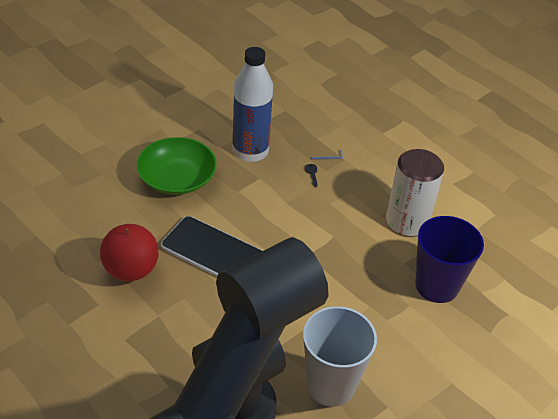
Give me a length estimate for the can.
roughly 0.132 m

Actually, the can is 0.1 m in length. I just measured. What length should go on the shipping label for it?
0.1 m

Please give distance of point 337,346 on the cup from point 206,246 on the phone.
roughly 0.196 m

